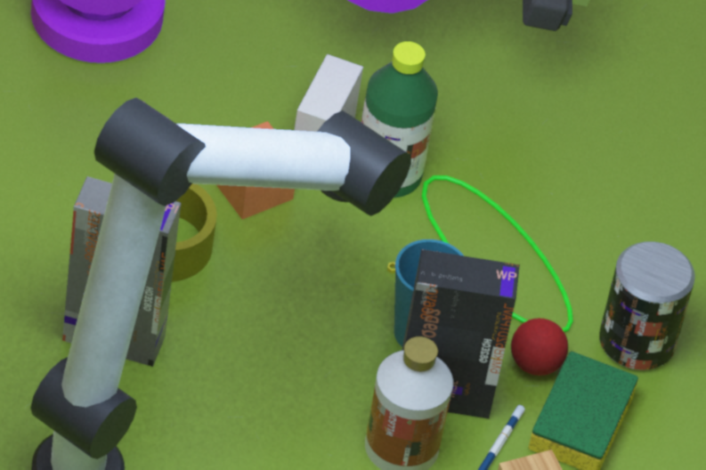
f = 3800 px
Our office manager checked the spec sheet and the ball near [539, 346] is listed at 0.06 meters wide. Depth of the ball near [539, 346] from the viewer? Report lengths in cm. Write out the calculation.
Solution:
Actual size = 6.0 cm (from the question)
Edges: (511, 346), (568, 346)
Apparent size = 568 - 511 = 57 px
Depth = focal length · actual size / apparent size = 3800 · 6.0 / 57 = 400.0 cm
